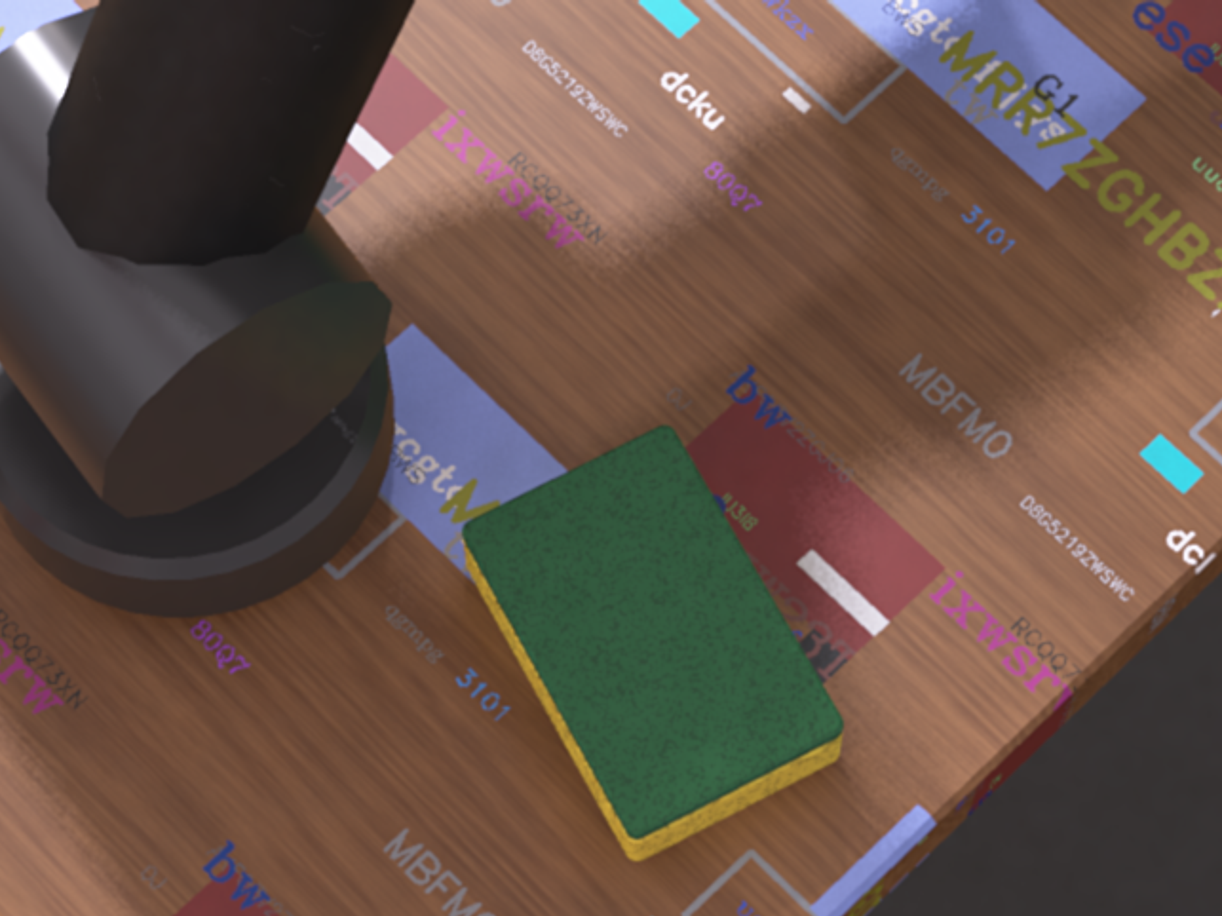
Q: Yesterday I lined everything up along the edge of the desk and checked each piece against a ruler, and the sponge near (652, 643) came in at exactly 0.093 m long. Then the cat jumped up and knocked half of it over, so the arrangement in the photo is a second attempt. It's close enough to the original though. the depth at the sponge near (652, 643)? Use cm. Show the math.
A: Real size ≈ 9.3 cm, as given
Edges: (562, 476), (745, 806)
Apparent size = sqrt((745 - 562)^2 + (806 - 476)^2) = 377 px
Focal length ≈ 3890 px
Distance = focal length * real size / apparent size = 3890 * 9.3 / 377 = 96.0 cm
